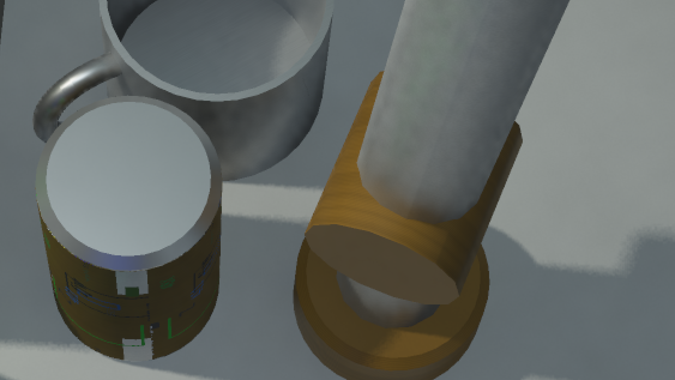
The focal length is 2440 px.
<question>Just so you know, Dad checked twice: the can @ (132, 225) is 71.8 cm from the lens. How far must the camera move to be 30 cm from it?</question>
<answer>That comes to 41.8 cm.</answer>
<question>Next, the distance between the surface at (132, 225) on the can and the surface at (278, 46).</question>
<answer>It comes to 15 cm.</answer>
